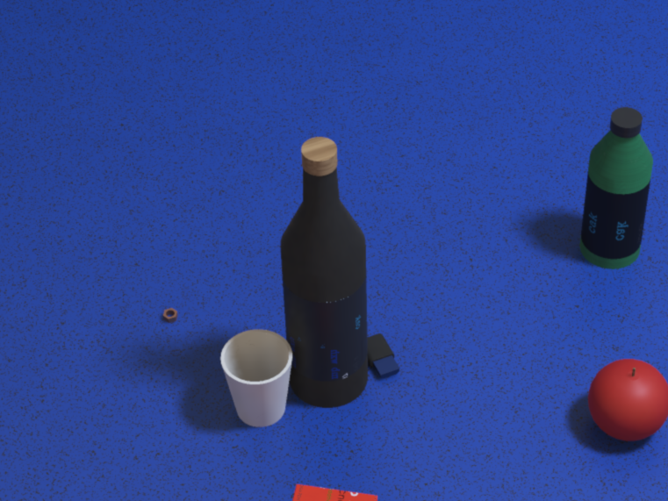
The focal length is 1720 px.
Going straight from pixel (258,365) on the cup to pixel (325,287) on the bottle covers 0.15 m.
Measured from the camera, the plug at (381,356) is 1.66 m away.
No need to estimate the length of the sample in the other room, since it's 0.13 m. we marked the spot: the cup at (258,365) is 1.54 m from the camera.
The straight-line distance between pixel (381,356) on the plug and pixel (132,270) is 0.27 m.
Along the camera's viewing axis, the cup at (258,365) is 1.54 m out.
